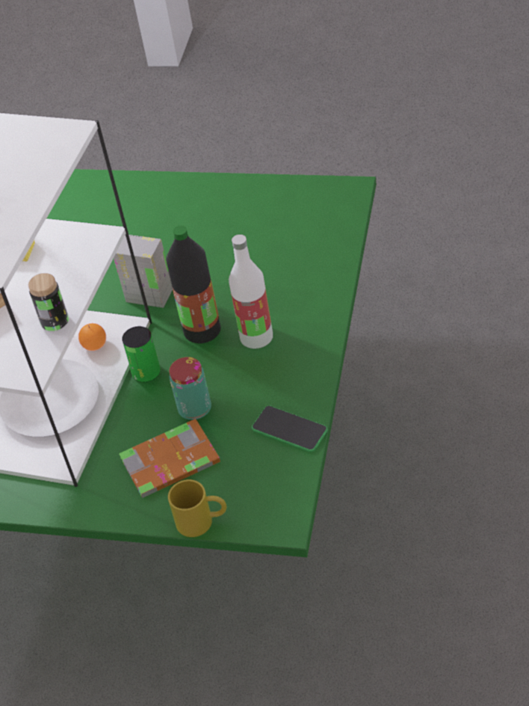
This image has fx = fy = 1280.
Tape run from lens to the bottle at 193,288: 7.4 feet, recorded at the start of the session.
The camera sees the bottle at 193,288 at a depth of 7.4 feet.
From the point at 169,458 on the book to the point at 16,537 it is 2.4 feet.
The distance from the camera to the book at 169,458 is 7.1 feet.
